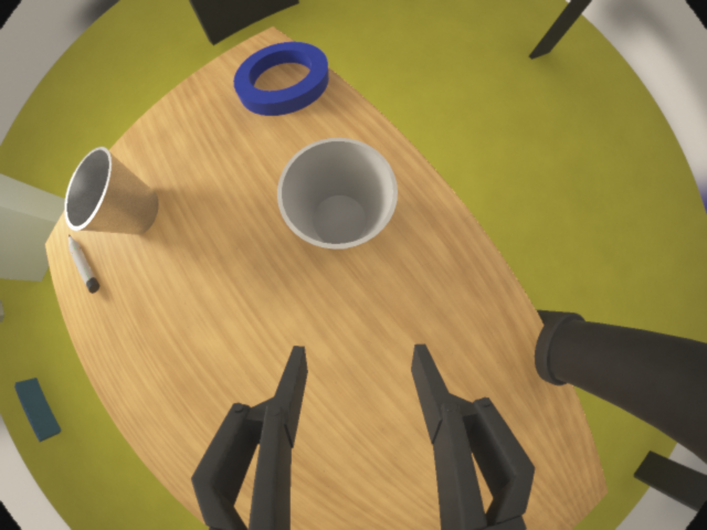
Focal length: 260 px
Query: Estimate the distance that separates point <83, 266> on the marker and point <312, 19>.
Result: Approx. 62.7 inches
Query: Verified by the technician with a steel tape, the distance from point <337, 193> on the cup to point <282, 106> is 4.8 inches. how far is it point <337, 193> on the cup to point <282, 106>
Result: 4.8 inches
